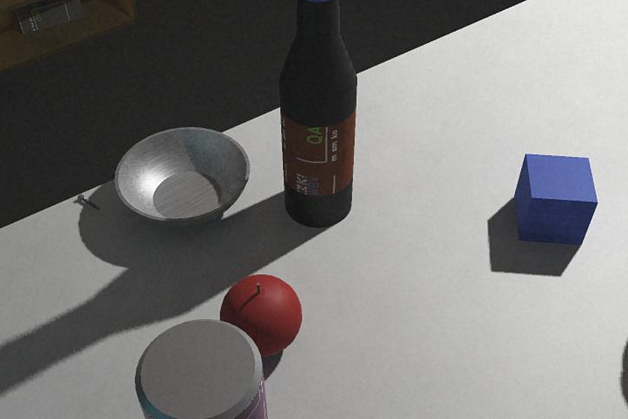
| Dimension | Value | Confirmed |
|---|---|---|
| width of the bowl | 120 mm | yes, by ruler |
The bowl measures 120 mm across.
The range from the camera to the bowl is 735 mm.
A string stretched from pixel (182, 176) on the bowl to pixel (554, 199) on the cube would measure 344 mm.
